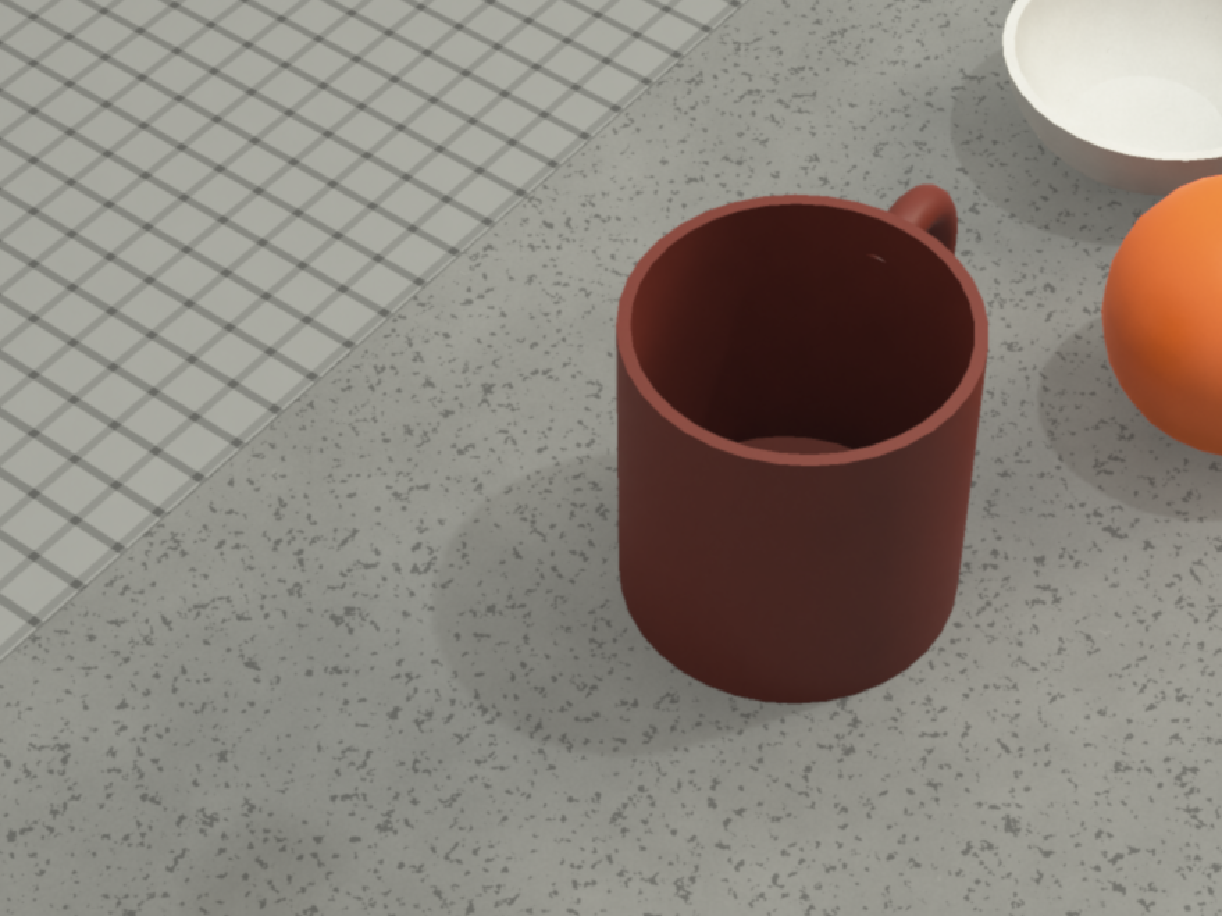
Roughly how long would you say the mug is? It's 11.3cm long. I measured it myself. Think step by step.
Real size ≈ 11.3 cm (your figure)
Answer: 11.3 cm
